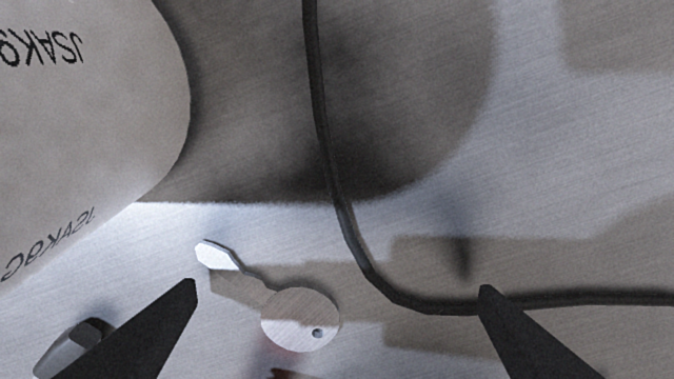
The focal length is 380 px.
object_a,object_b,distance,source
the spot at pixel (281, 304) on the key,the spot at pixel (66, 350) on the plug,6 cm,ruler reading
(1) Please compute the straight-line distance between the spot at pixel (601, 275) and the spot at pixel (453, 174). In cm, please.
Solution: 5 cm.
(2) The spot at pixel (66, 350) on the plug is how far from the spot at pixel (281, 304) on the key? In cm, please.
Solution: 6 cm.
